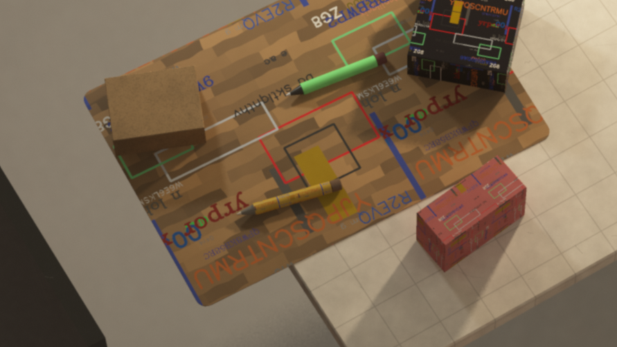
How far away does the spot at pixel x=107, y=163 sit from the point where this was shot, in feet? Depth: 15.8 feet.
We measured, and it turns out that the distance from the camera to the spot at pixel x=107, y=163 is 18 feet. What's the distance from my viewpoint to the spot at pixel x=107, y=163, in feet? No need to estimate: it's 18 feet.
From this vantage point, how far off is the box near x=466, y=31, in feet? That's 14.8 feet.
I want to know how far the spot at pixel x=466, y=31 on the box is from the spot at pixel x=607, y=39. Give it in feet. I get 0.7 feet.
